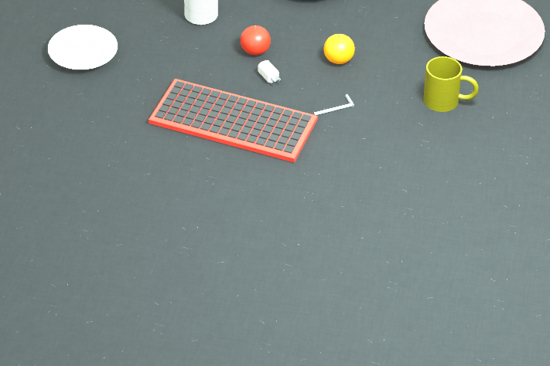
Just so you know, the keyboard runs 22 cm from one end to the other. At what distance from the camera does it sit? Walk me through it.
True span ≈ 22.0 cm, as given
Endpoints: (161, 100), (306, 139)
Span in pixels = sqrt((306 - 161)^2 + (139 - 100)^2) = 150 px
Focal length ≈ 1860 px
Distance from the camera = focal length * true span / span in pixels = 1860 * 22.0 / 150 = 272.8 cm
